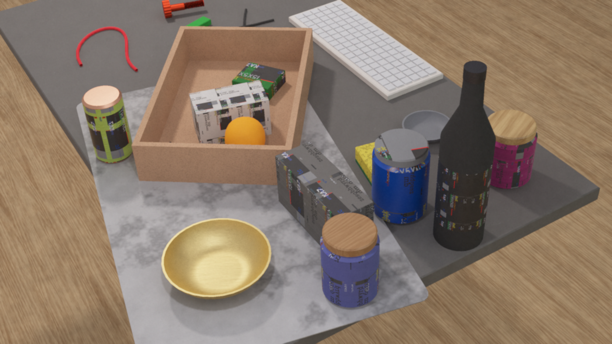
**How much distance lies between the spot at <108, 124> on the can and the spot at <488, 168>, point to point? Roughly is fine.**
Roughly 63 cm.

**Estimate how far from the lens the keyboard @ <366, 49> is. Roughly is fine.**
I'd estimate 167 cm.

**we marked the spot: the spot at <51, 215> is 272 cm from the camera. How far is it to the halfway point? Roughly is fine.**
Going by the figure you gave, it's 136 cm.

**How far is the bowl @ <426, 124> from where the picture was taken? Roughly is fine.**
It's 150 cm away.

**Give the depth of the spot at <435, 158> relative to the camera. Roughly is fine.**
The depth is 143 cm.

